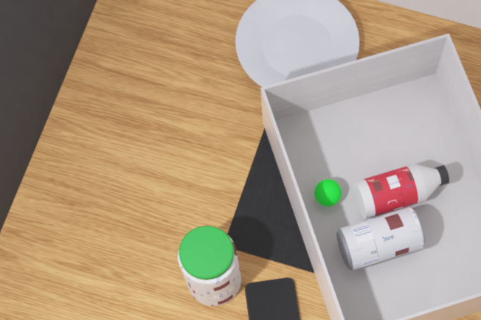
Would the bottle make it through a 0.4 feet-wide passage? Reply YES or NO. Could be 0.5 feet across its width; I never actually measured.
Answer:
YES.
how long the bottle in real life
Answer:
About 0.5 feet.
